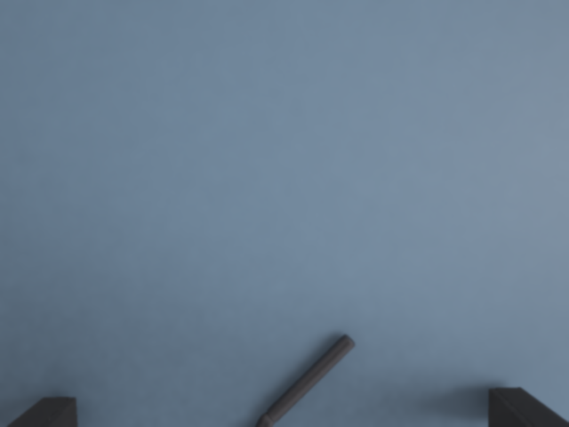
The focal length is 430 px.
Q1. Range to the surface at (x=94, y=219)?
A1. 9.1 centimetres

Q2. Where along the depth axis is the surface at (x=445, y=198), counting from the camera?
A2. 9.2 centimetres

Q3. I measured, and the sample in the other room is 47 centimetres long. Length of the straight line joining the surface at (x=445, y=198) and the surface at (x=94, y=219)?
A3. 7.4 centimetres

